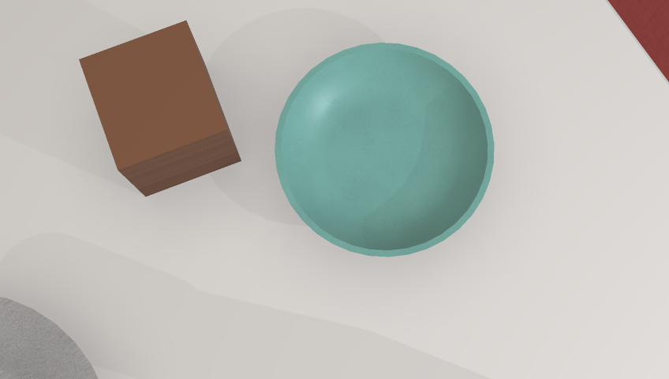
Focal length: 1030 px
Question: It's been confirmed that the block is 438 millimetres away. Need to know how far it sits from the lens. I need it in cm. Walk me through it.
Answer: Depth = 43.8 cm (from the question)
Answer: 43.8 cm
